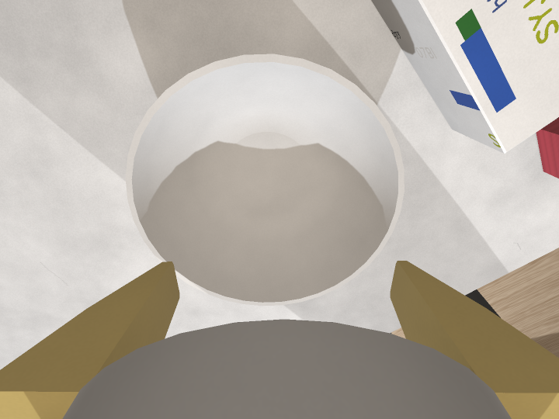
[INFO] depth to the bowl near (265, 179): 19.4 cm
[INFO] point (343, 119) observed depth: 15.8 cm
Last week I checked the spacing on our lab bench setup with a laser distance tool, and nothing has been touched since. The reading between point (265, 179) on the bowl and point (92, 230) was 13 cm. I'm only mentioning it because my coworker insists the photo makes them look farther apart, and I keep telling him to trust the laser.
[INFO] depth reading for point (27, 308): 24.8 cm
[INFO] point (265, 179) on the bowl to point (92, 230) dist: 13 cm
